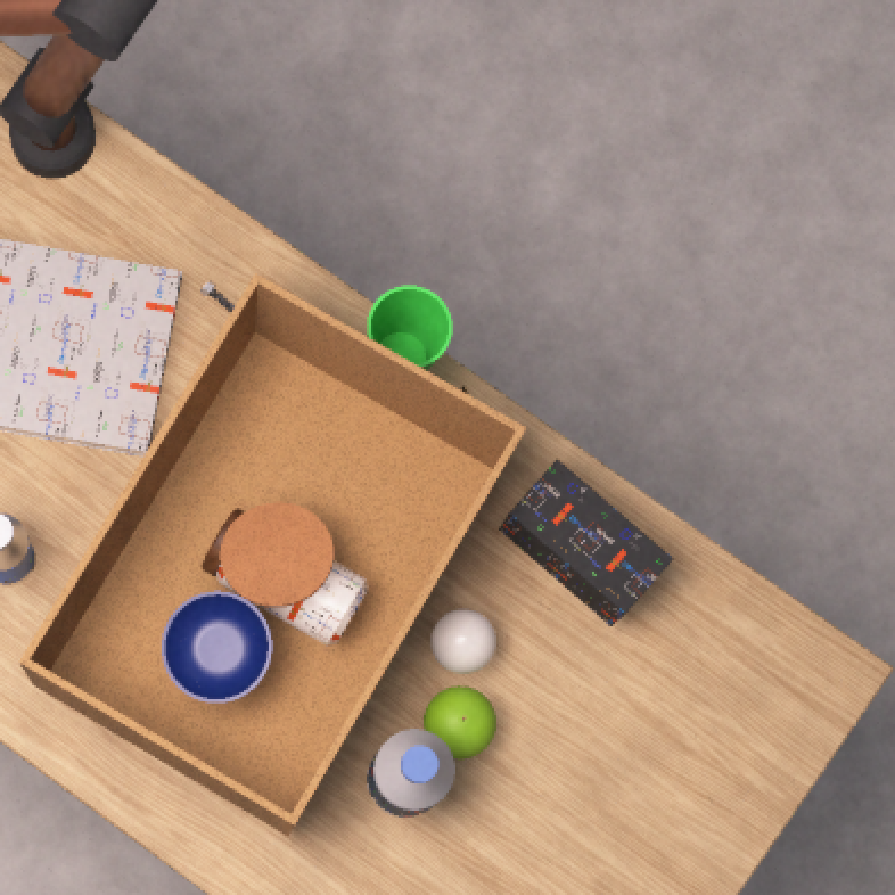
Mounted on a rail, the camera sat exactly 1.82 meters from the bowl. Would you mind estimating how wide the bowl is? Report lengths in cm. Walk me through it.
Depth ~ 182.0 cm (your figure)
Opposite edges: (162, 647), (269, 647)
Span in the image = 269 - 162 = 107 px
Focal length ~ 2580 px
Real span = depth * span in the image / focal length = 182.0 * 107 / 2580 = 7.5 cm
